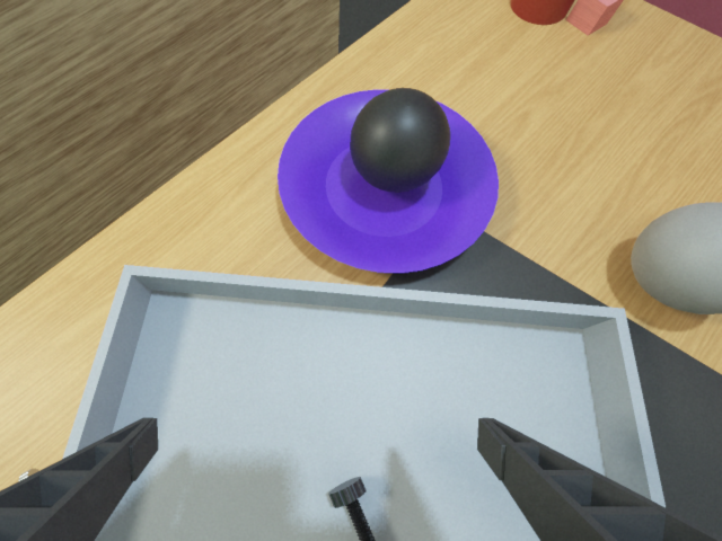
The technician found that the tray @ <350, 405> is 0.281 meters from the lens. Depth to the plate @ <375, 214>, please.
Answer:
0.343 meters.
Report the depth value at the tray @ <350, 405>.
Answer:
0.281 meters.
